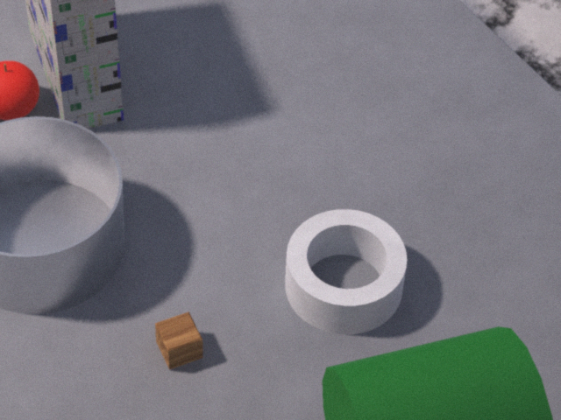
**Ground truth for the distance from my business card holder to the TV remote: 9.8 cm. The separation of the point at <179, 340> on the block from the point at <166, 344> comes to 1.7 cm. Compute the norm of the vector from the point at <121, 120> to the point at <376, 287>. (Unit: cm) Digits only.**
48.5

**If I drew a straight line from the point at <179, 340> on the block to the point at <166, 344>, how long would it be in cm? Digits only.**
1.7

